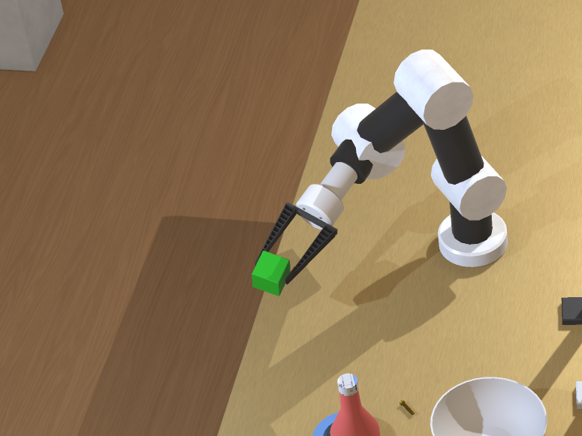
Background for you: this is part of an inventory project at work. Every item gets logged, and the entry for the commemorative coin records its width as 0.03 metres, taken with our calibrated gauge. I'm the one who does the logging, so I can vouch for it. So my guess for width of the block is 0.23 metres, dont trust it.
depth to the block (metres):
3.3
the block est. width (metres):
0.06
